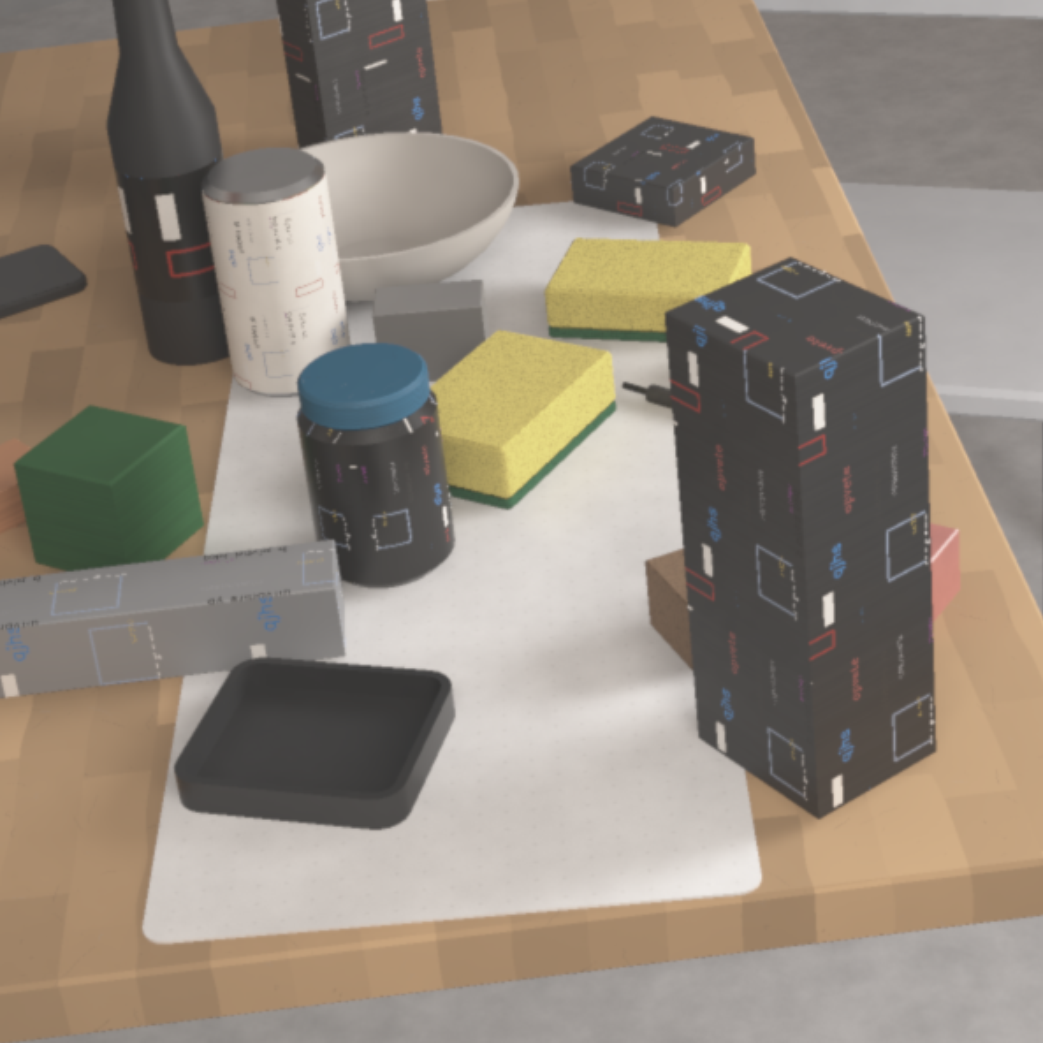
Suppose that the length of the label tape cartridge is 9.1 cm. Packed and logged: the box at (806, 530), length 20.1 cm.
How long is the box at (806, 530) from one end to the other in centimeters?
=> 20.1 cm
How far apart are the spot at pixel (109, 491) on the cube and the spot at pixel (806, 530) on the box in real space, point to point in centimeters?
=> approx. 34.9 cm
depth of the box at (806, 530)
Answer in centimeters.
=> approx. 86.5 cm
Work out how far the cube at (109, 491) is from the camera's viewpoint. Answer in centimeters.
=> approx. 109.1 cm
